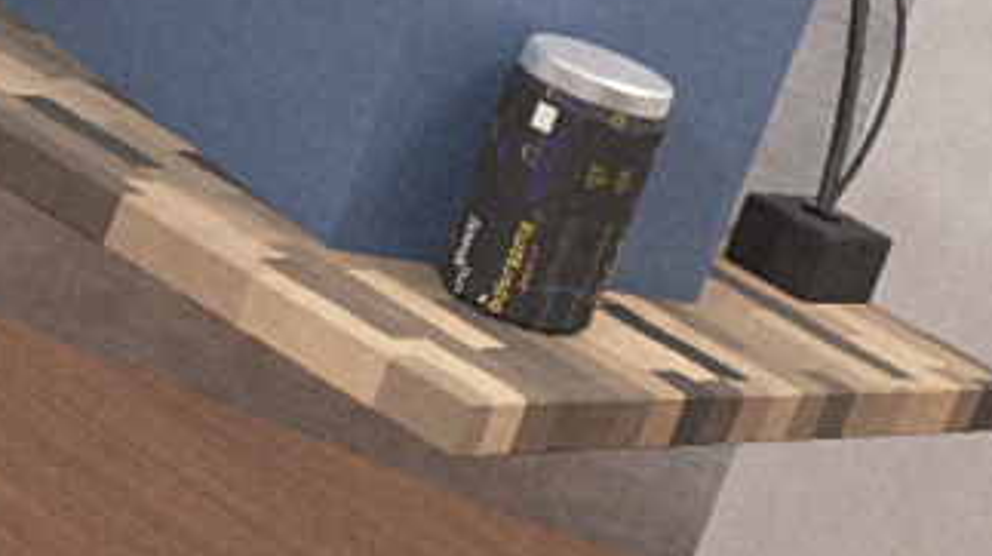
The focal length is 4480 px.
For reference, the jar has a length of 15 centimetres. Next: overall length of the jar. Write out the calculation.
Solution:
Physical size = 15.0 cm (your figure)
So the length is 15.0 cm.
